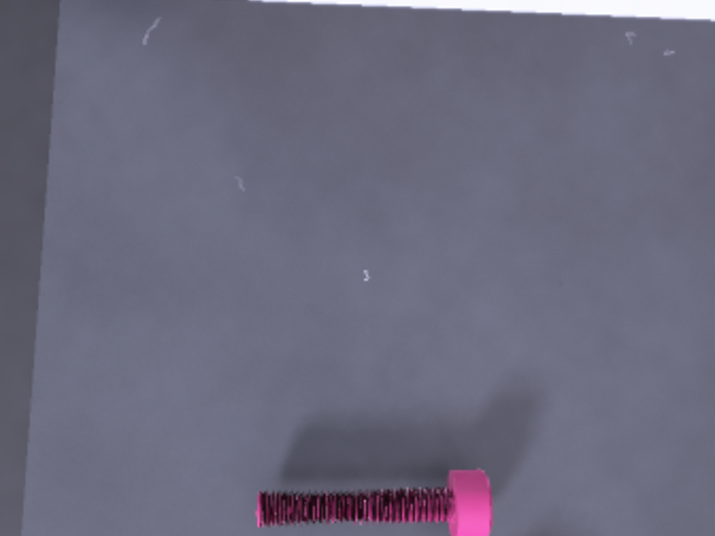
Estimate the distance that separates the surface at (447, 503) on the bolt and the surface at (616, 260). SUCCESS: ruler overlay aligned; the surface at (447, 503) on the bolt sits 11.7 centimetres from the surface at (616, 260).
I get 11.7 centimetres.
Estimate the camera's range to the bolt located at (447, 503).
22.1 centimetres.
